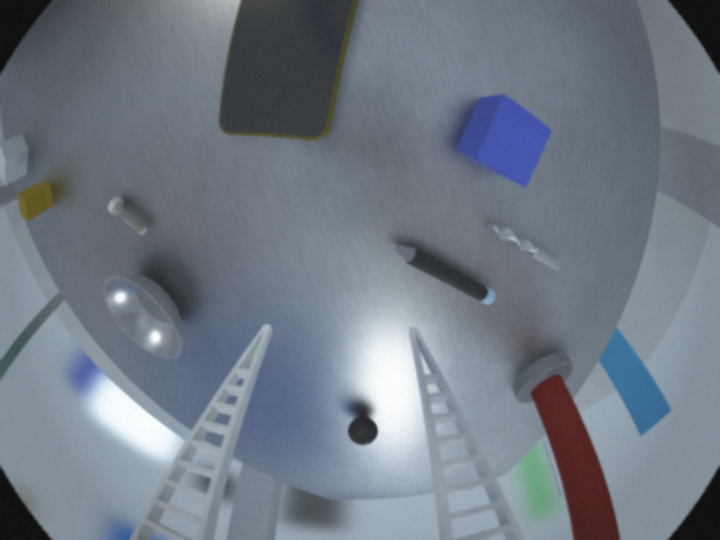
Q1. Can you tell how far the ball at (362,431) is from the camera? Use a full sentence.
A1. The range from the camera to the ball at (362,431) is 10.6in.

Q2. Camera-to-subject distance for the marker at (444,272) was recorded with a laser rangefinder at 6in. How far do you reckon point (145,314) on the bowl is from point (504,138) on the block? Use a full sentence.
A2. The direct distance between point (145,314) on the bowl and point (504,138) on the block works out to 12.4in.

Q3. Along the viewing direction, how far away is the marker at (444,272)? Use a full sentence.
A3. Seen from the camera, the marker at (444,272) lies at a depth of 6in.

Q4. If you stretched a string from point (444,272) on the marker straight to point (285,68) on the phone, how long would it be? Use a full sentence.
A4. From point (444,272) on the marker to point (285,68) on the phone it is 5.8in.

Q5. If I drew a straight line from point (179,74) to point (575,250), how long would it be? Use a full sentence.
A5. The distance from point (179,74) to point (575,250) is 12in.

